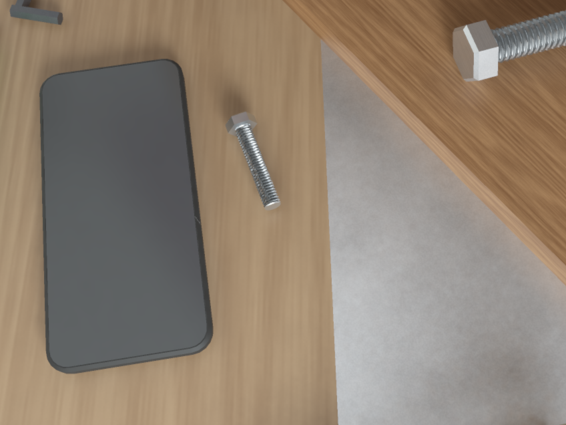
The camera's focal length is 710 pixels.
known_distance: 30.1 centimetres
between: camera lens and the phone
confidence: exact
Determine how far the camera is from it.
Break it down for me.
Depth ≈ 30.1 cm, as given
There's nothing to calculate: the depth is 30.1 cm.
